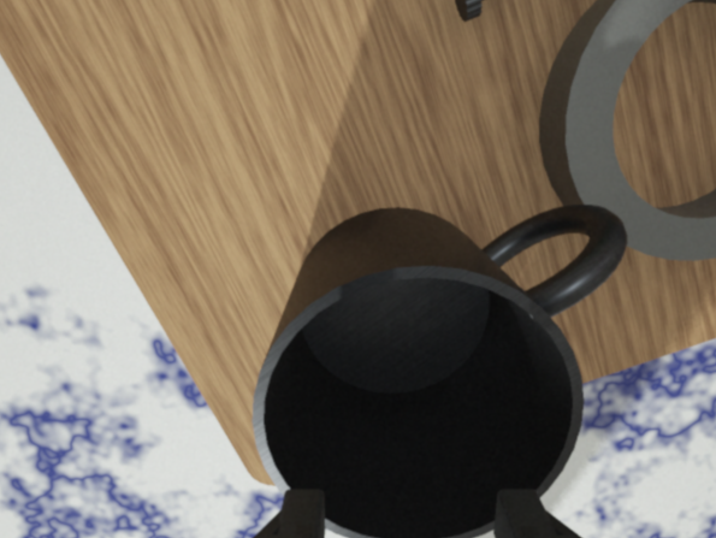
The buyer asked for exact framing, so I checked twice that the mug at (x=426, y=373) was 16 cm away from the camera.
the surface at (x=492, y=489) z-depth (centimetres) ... 10.9
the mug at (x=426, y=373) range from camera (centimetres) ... 16
